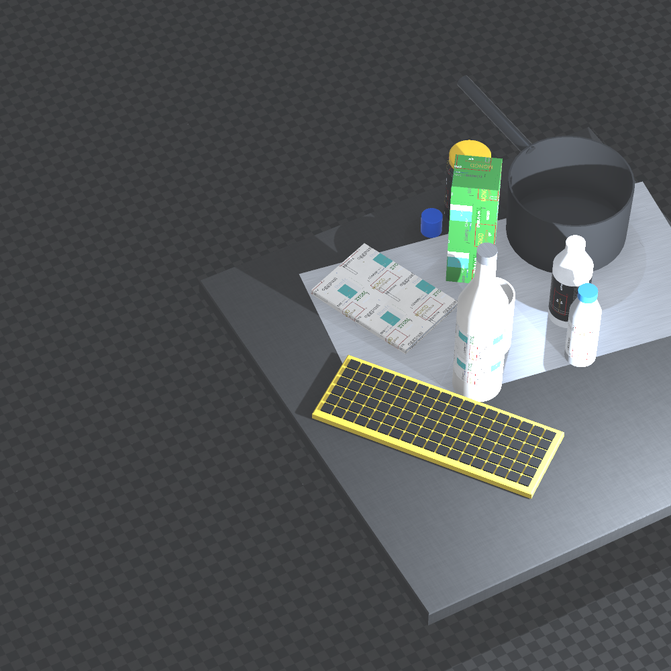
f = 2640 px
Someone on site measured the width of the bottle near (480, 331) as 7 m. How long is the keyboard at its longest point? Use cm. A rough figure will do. It comes to about 36 centimeters.
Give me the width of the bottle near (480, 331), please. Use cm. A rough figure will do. It looks closer to 7 centimeters, so I'd double-check that 7 m.
